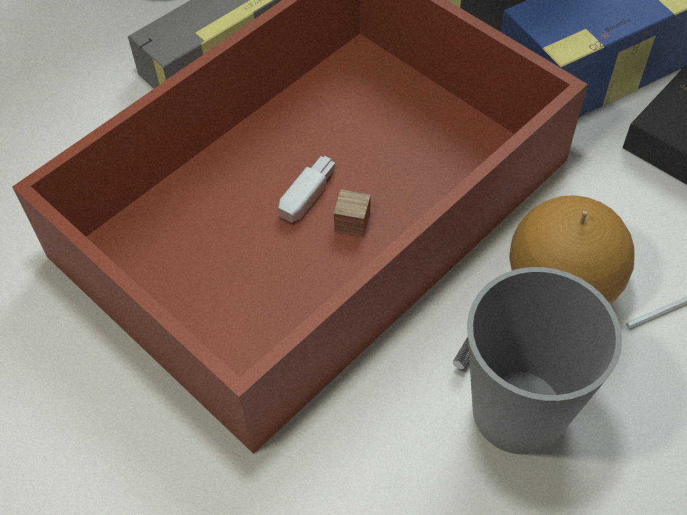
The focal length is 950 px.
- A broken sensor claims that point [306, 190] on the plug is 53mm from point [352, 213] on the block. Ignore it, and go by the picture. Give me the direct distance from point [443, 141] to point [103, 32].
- 286mm
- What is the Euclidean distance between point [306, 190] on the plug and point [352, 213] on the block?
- 39mm
